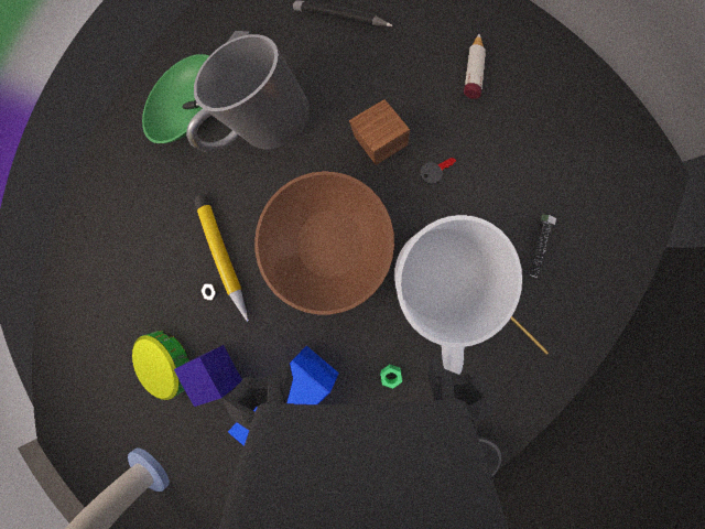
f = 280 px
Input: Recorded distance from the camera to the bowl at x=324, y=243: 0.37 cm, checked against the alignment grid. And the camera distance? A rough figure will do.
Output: Roughly 27 cm. The 0.37 cm figure must have the wrong number or unit.
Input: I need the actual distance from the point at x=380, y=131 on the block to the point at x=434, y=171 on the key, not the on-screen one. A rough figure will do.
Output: approx. 7 cm
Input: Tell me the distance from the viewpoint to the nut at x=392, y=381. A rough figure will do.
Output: approx. 26 cm
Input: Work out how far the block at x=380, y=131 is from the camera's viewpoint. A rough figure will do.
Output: approx. 22 cm
